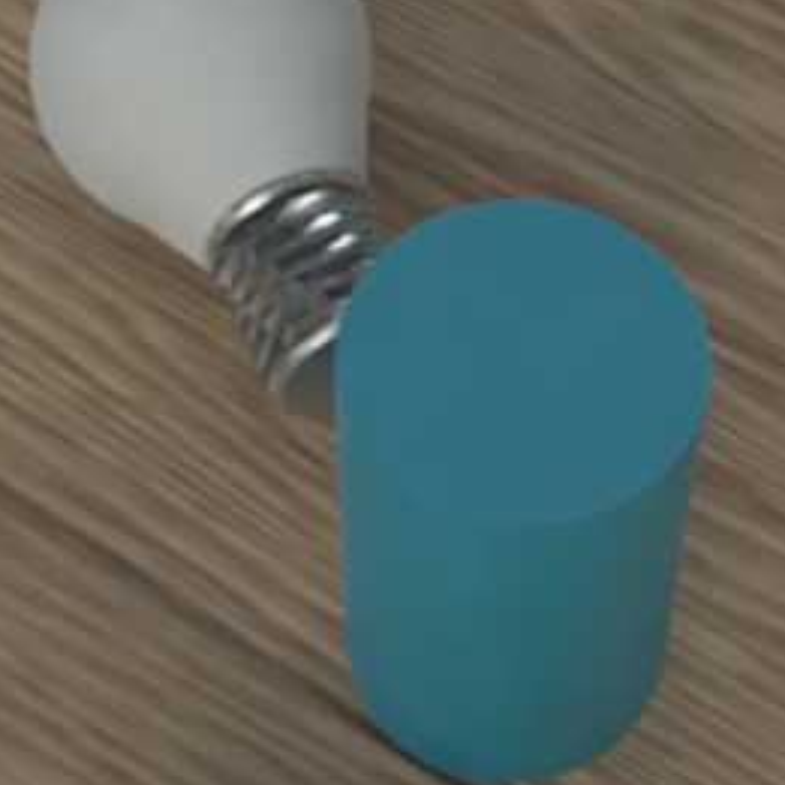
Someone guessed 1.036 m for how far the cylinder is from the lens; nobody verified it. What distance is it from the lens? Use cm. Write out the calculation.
Physical span ≈ 4.4 cm
Edge pixels: (341, 491), (690, 491)
Apparent span = 690 - 341 = 349 px
Focal length ≈ 3310 px
Depth = focal length × physical span / apparent span = 3310 × 4.4 / 349 = 41.7 cm
